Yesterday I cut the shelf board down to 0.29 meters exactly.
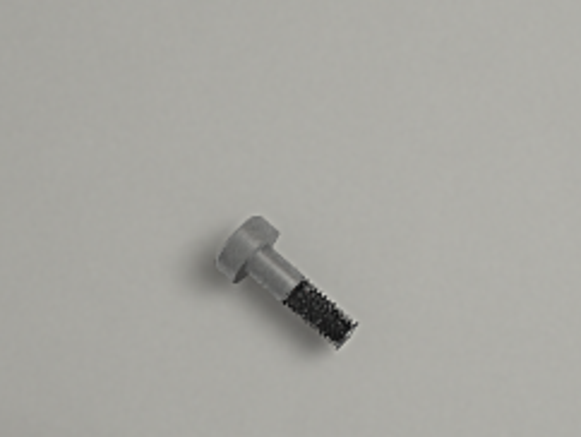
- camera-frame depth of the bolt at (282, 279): 0.29 meters
